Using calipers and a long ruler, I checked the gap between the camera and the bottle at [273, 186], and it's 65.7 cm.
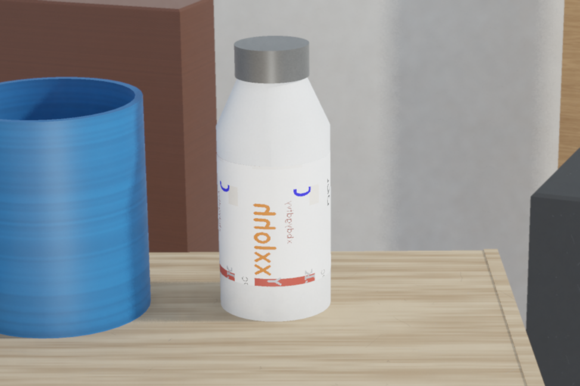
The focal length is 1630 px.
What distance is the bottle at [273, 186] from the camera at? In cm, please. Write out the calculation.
Distance ~ 65.7 cm (as stated)
There's nothing to calculate: the depth is 65.7 cm.
